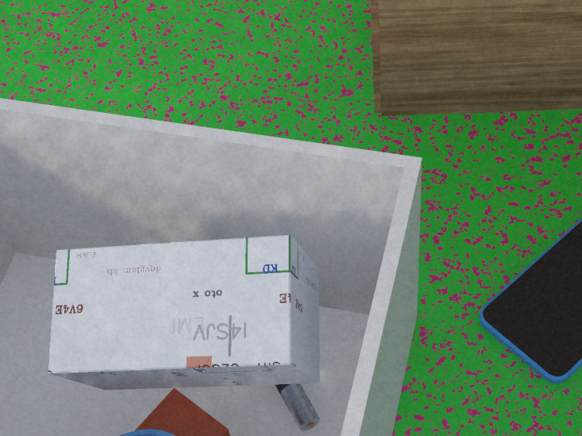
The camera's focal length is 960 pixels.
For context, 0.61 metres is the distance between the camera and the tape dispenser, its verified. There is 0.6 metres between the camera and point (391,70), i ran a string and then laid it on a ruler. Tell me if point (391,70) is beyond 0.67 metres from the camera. no
